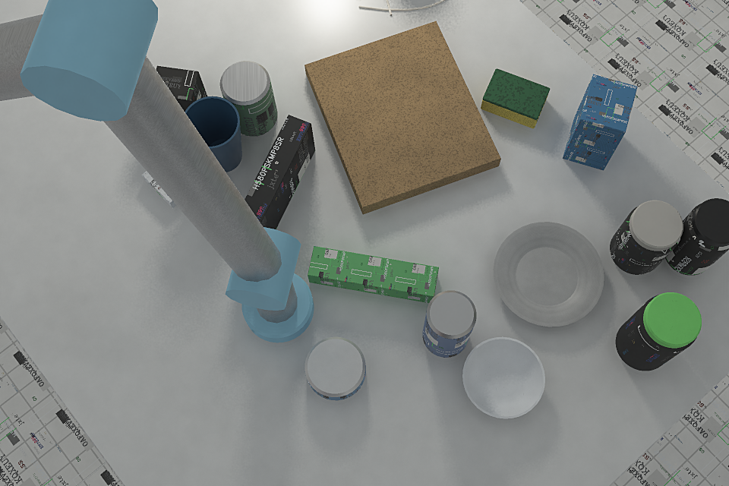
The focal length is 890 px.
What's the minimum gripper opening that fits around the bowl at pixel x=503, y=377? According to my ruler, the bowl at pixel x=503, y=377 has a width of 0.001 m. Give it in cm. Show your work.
0.001 m can't be right, so I'll go by the picture.
Depth ≈ 124.1 cm
Opposite edges: (462, 377), (544, 377)
Span in the image = 544 - 462 = 82 px
True span = depth × span in the image / focal length = 124.1 × 82 / 890 = 11.4 cm
